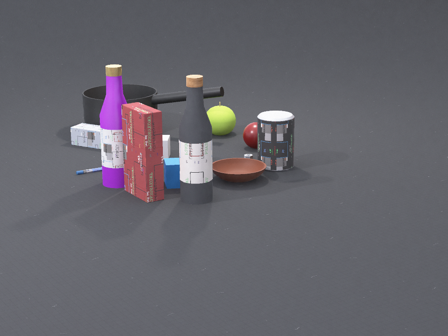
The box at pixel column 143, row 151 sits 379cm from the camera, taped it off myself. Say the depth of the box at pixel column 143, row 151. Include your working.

Distance from the camera = 379.0 cm, as given
So the depth is 379.0 cm.
